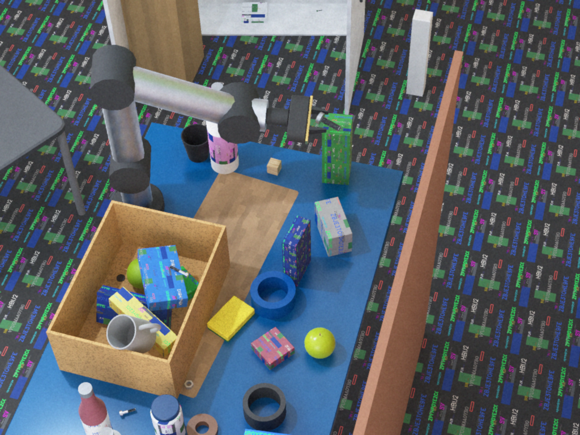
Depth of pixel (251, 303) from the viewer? roughly 2.82 m
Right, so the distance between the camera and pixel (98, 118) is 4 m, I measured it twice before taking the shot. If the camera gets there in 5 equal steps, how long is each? 0.8 m
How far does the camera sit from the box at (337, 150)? roughly 2.73 m
